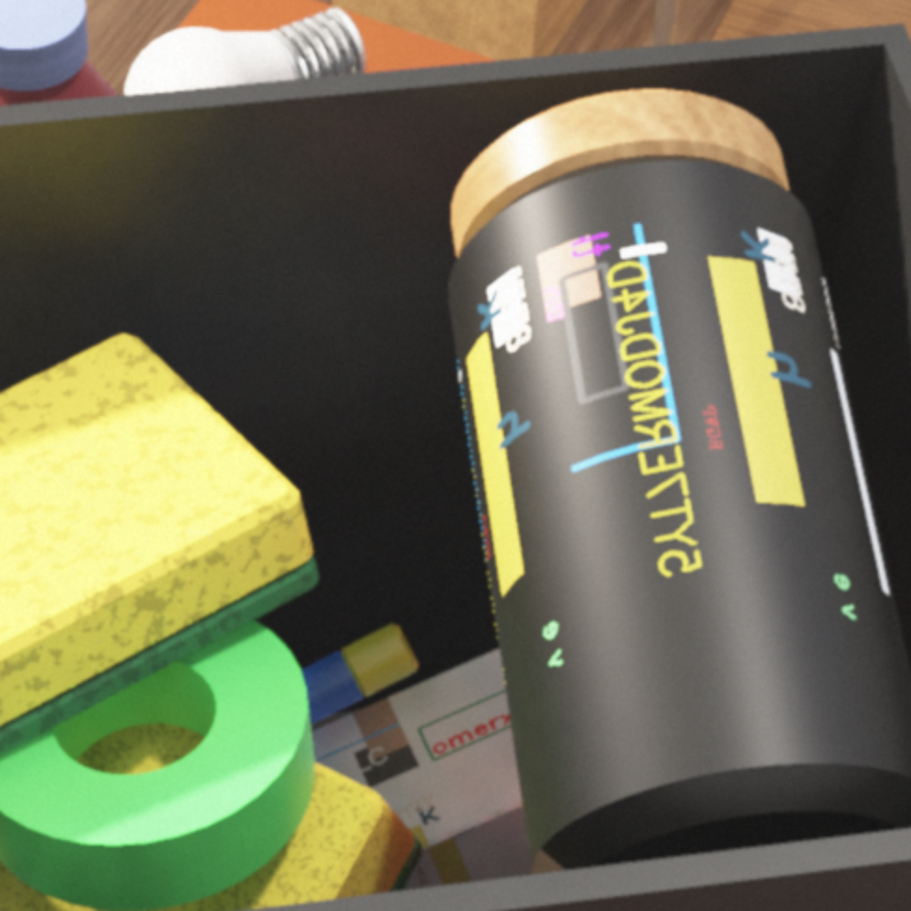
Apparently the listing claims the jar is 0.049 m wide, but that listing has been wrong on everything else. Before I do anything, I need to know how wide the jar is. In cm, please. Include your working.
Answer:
Depth ≈ 47.9 cm
Edge pixels: (478, 502), (860, 446)
Span in pixels = √((860 - 478)² + (502 - 446)²) = 386 px
Focal length ≈ 2630 px
Physical span = depth × span in pixels / focal length = 47.9 × 386 / 2630 = 7.0 cm
